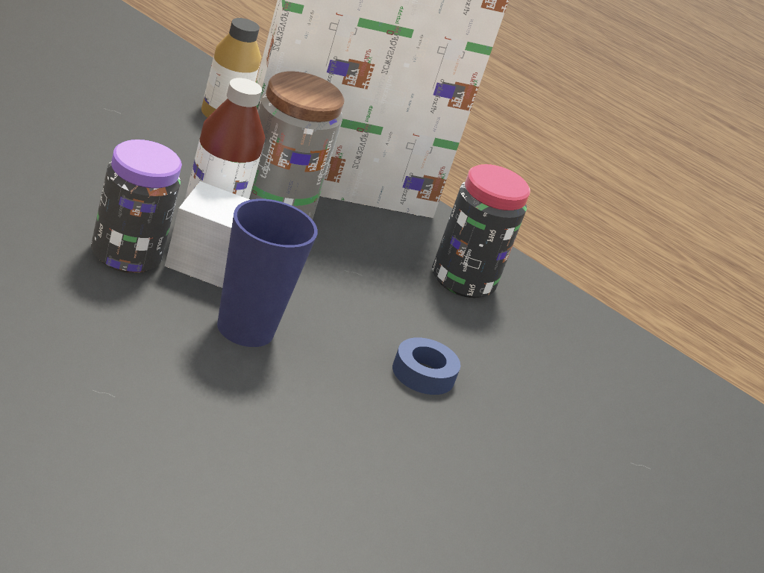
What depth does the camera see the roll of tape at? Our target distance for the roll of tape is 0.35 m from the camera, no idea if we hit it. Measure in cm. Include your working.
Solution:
True size ≈ 5.6 cm
Endpoints: (396, 355), (456, 377)
Size in pixels = √((456 − 396)² + (377 − 355)²) = 64 px
Focal length ≈ 1540 px
Depth = focal length × true size ÷ size in pixels = 1540 × 5.6 ÷ 64 = 134.8 cm
